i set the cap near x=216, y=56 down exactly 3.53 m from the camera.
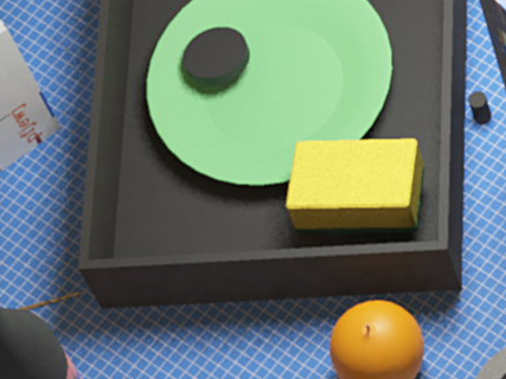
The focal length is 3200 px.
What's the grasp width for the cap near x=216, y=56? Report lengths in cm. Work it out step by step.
Depth = 353.0 cm, as given
Edges: (188, 70), (246, 41)
Span in the image = √((246 − 188)² + (70 − 41)²) = 65 px
Real span = depth × span in the image ÷ focal length = 353.0 × 65 ÷ 3200 = 7.2 cm
